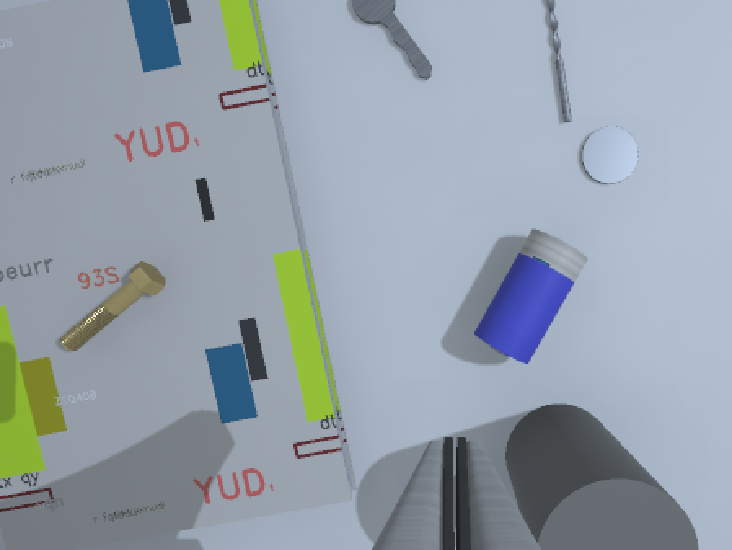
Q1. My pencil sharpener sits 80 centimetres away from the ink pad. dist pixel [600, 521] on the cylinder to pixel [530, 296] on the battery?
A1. 8.6 centimetres

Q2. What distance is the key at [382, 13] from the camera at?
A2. 23.2 centimetres

